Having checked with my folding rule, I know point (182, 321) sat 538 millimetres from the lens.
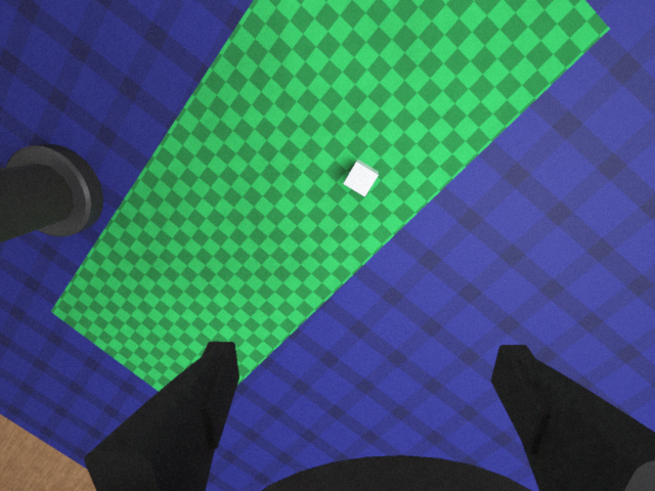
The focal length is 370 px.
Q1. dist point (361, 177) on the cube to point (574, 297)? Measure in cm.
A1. 30.4

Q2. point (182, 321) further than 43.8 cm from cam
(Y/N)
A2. Y

